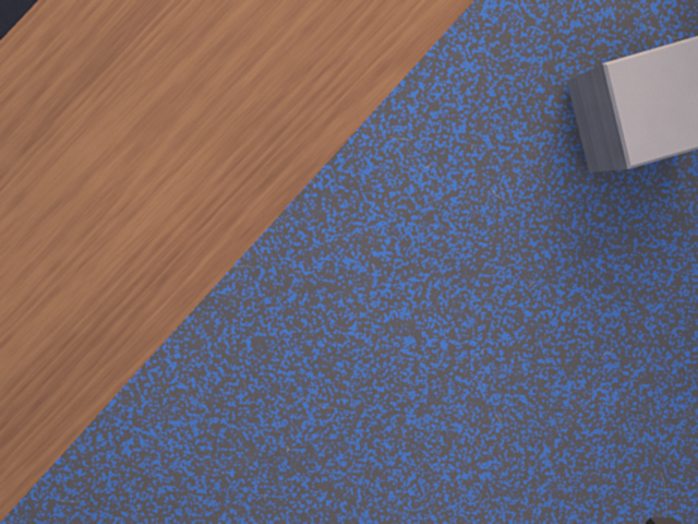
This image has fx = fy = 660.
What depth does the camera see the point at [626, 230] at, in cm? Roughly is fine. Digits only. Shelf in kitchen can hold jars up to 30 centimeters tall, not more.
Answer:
22
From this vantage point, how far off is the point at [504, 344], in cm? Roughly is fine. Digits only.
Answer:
22
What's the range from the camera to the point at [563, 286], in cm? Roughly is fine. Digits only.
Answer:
22
